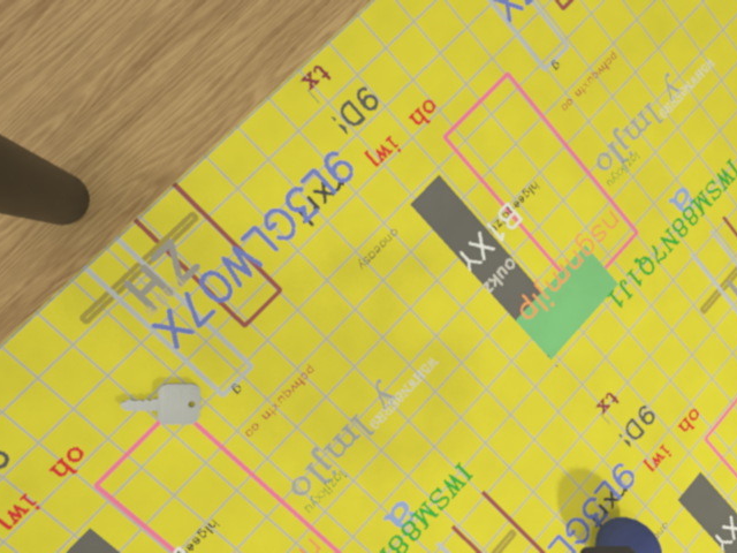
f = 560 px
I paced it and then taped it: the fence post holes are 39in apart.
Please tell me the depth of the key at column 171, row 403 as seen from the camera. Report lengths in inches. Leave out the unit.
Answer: 13.3
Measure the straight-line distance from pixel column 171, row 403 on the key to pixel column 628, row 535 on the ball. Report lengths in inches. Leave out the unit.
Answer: 12.5
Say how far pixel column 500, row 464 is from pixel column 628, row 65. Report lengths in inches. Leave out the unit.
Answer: 11.9
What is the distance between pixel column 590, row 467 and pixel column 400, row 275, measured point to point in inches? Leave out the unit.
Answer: 8
